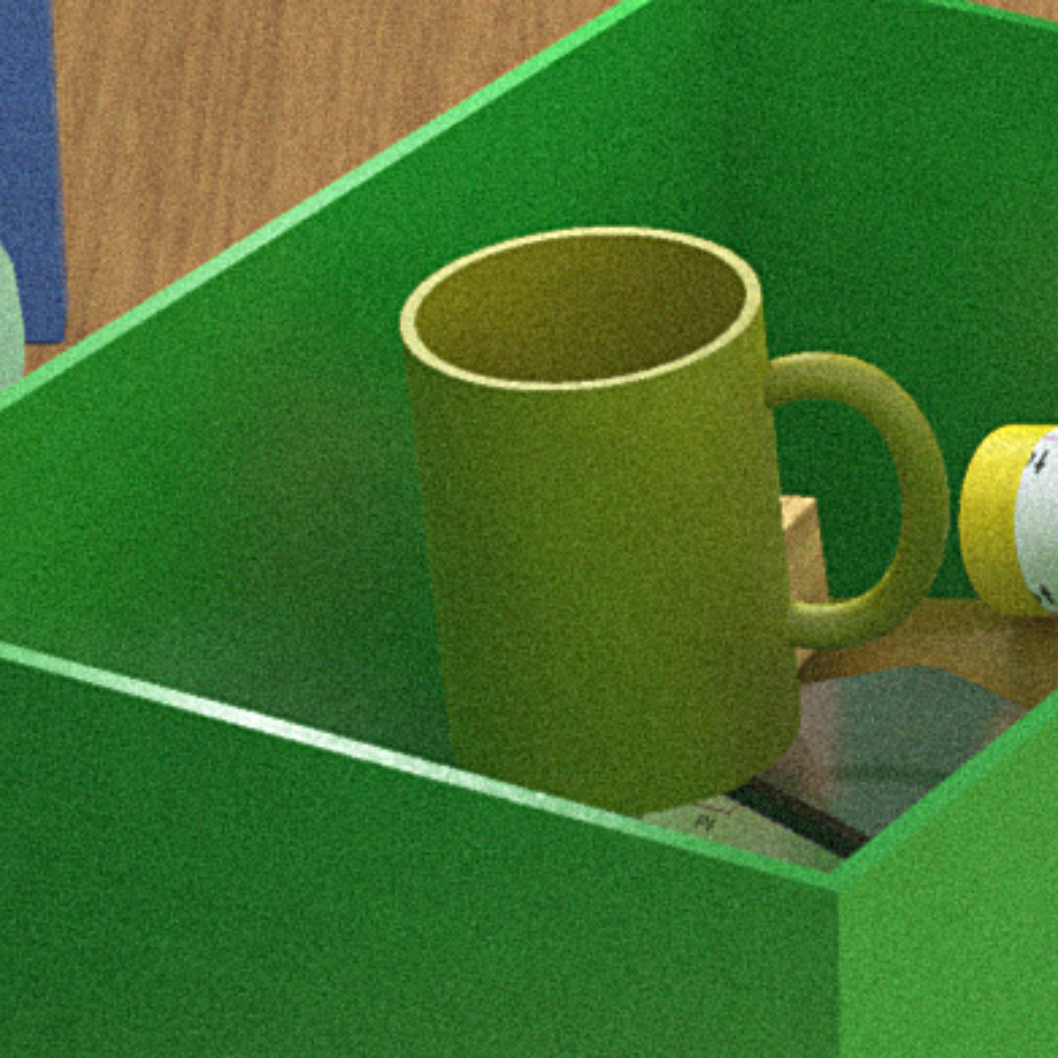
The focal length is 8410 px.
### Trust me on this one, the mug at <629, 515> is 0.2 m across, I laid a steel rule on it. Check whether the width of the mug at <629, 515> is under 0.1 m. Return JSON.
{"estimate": false}

